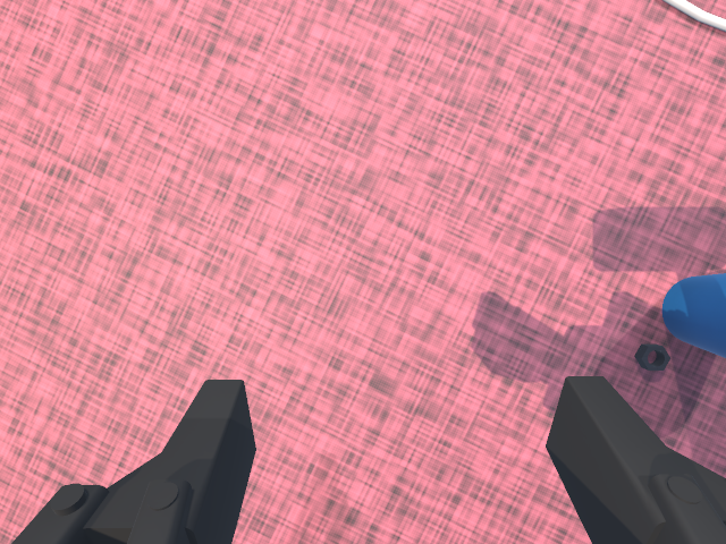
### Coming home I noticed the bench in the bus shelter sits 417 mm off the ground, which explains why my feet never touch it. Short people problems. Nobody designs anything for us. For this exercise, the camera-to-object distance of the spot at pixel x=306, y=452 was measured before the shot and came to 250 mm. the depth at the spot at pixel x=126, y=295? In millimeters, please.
256

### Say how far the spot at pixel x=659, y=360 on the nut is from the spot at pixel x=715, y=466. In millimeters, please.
69

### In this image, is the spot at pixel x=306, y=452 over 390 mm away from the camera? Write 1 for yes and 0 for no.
0

